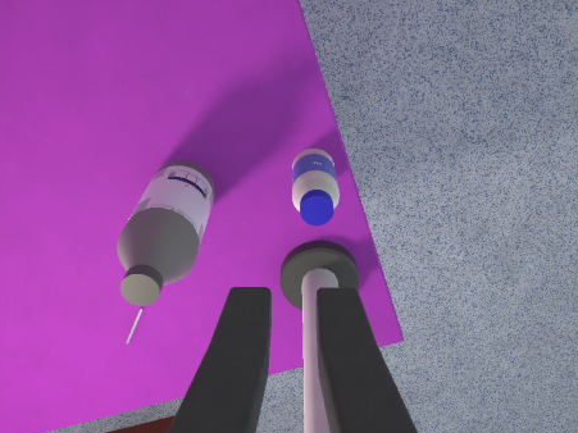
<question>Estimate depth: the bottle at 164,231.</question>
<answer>0.432 m or so.</answer>
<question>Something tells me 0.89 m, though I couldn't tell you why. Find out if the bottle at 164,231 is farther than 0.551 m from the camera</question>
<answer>No.</answer>
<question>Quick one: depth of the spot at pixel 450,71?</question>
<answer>About 1.144 m from the camera.</answer>
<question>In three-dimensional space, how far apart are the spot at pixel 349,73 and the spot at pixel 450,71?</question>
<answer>It comes to 0.22 m.</answer>
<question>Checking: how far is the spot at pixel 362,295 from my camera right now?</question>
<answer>Its depth is about 0.628 m.</answer>
